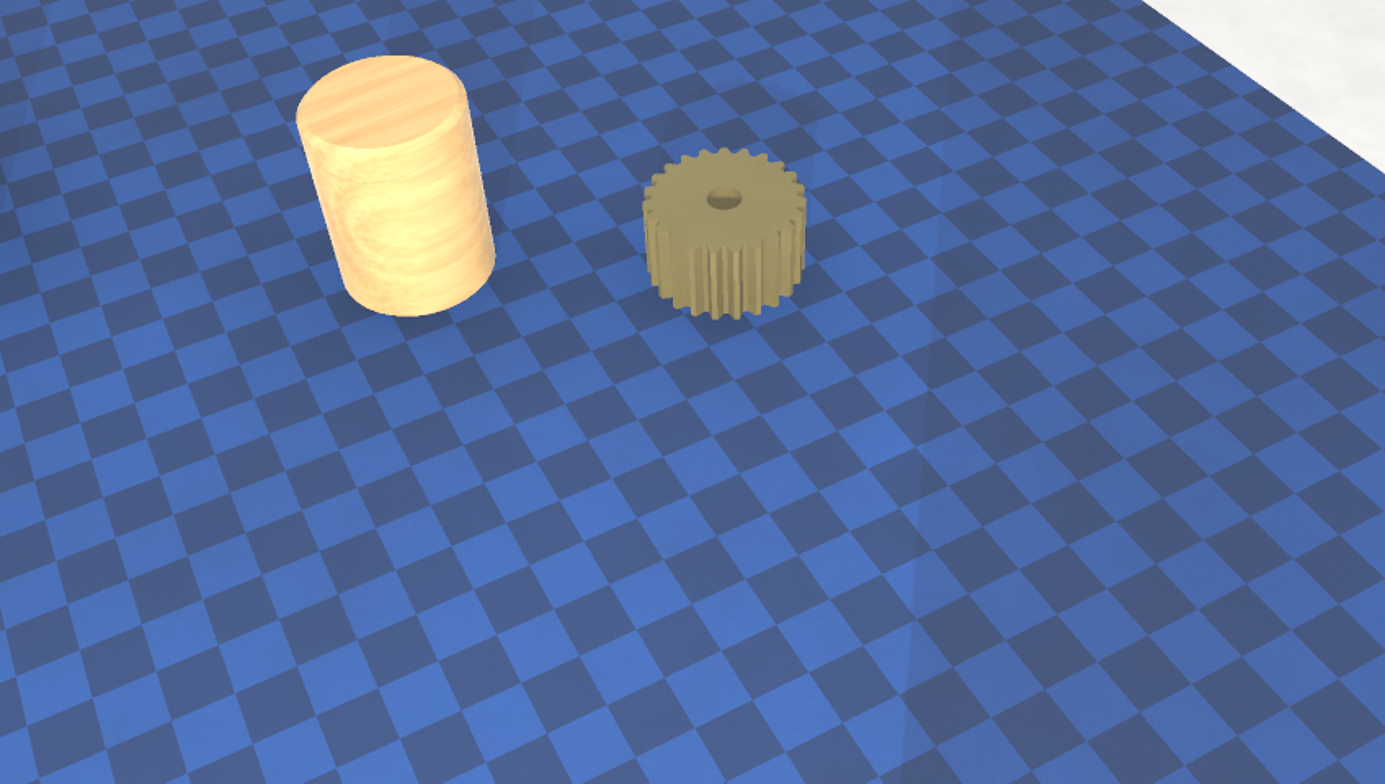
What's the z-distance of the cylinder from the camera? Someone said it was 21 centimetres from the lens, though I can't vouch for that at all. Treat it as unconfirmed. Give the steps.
Actual span ≈ 5.6 cm
Endpoints: (367, 59), (440, 310)
Apparent span = sqrt((440 - 367)^2 + (310 - 59)^2) = 261 px
Focal length ≈ 1410 px
Depth = focal length * actual span / apparent span = 1410 * 5.6 / 261 = 30.3 cm
